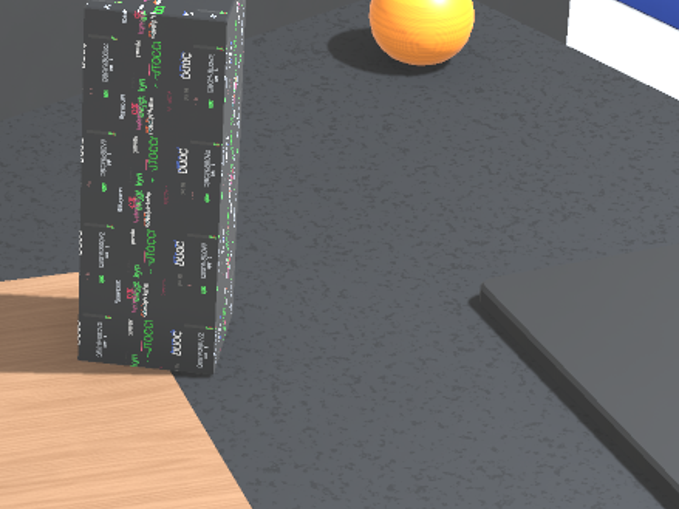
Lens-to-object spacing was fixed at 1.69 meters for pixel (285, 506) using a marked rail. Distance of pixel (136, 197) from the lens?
1.75 meters.
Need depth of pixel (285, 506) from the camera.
1.69 meters.
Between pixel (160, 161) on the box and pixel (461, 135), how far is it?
0.34 meters.
